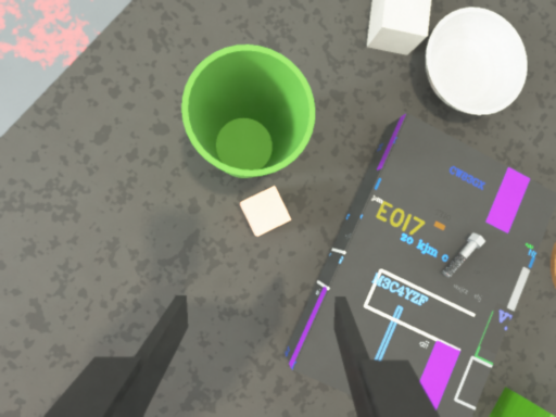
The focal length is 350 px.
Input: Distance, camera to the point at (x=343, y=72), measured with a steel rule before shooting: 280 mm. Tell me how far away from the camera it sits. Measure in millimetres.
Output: The answer is 280 mm.
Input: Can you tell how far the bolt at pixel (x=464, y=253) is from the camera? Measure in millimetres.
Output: 247 mm from the camera.
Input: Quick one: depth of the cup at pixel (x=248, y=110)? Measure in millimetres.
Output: That's 251 mm.
